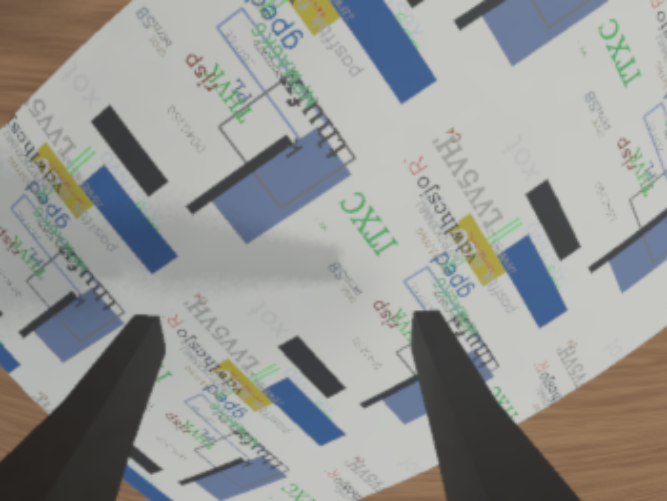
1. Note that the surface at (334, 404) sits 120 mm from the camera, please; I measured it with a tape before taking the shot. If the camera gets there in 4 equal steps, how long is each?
That comes to 30 mm.
